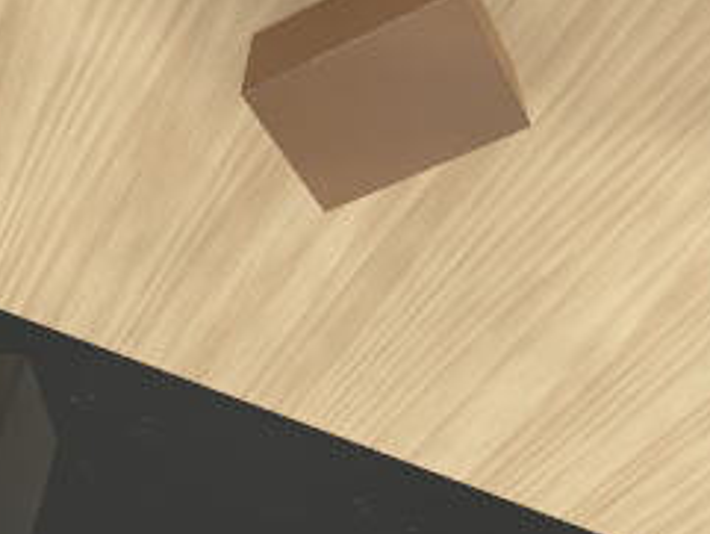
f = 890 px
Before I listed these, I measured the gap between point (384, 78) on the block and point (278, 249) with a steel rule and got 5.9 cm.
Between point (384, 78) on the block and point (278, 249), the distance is 5.9 cm.
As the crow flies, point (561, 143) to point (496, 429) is 8.3 cm.
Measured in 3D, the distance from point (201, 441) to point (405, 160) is 26.9 cm.
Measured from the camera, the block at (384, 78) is 13 cm away.
